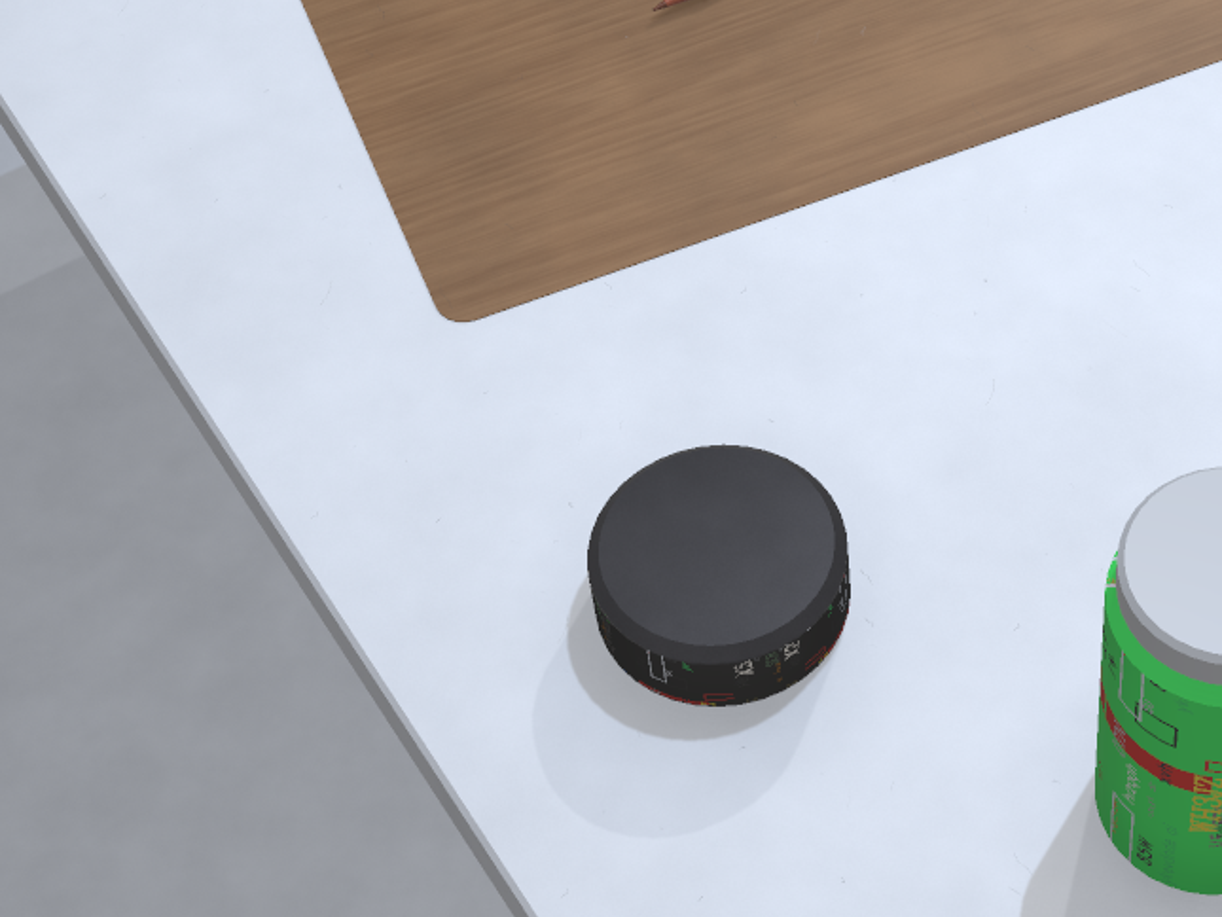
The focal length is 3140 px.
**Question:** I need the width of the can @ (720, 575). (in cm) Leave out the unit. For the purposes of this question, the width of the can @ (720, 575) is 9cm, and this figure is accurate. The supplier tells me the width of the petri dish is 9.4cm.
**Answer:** 9

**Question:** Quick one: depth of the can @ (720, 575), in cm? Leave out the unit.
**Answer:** 109

